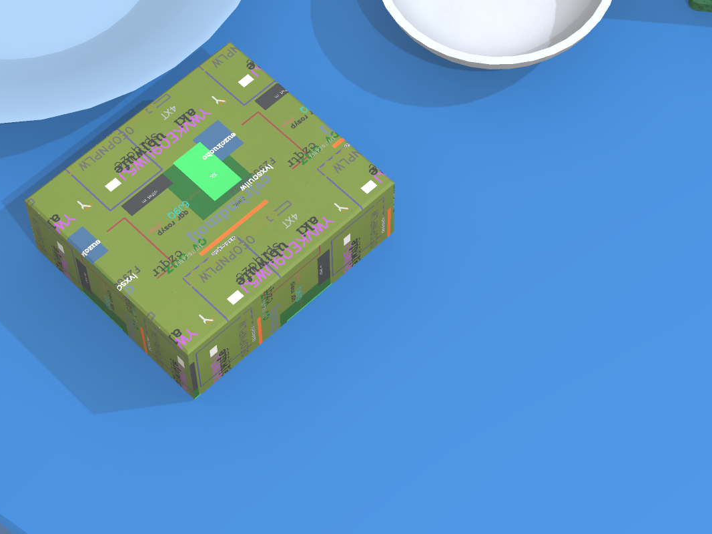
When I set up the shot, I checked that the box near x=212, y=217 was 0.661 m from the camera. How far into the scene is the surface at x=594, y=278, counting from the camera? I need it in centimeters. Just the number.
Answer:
68.6
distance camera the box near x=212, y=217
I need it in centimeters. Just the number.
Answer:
66.1
